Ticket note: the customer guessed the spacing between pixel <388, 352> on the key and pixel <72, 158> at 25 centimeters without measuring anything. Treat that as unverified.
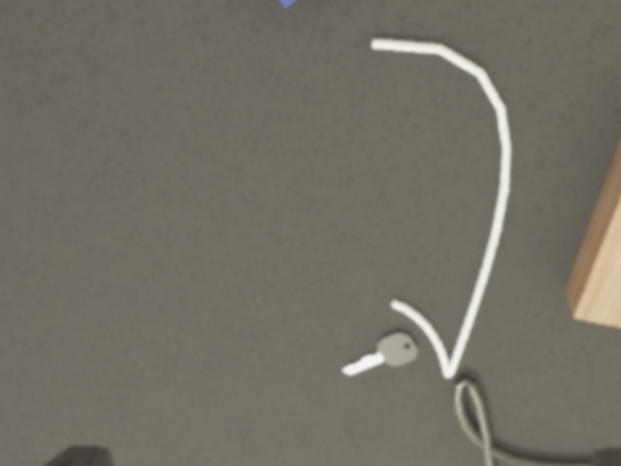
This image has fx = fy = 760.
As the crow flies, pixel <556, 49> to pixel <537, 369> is 18 centimeters.
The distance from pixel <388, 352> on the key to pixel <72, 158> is 20 centimeters.
